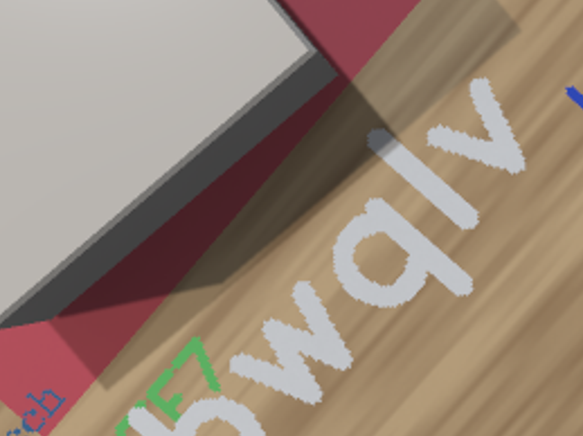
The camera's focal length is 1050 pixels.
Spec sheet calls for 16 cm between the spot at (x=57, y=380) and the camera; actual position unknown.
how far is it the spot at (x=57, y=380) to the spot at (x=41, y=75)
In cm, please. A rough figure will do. 5
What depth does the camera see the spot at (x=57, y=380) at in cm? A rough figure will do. 18
